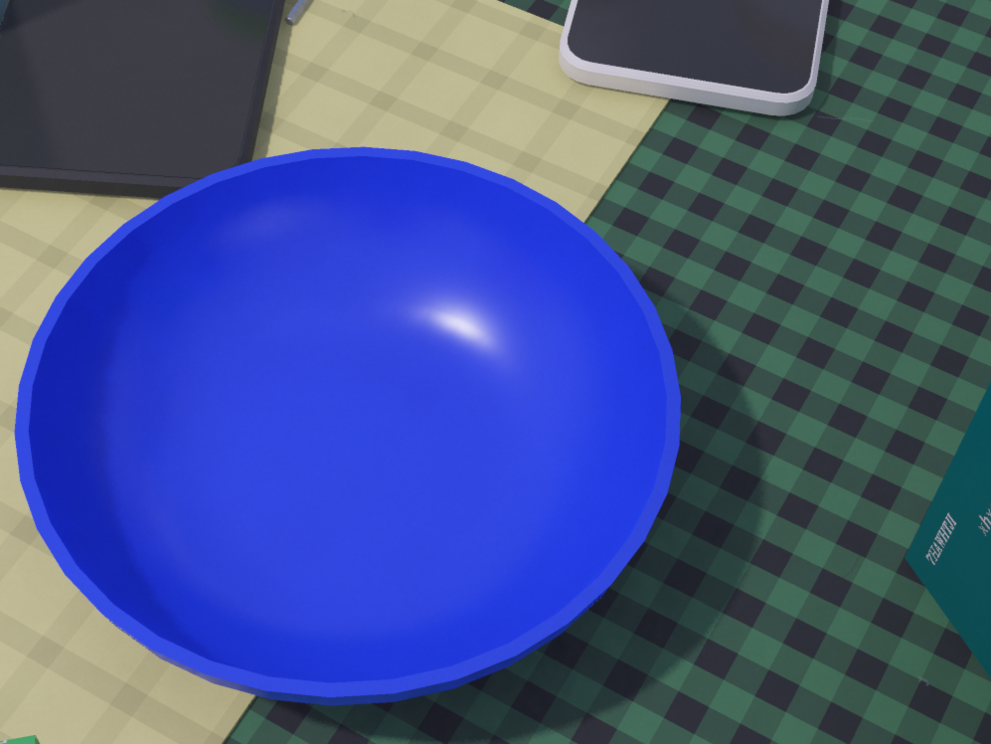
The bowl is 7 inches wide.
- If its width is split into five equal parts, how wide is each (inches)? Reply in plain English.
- That would be 1.4 inches.
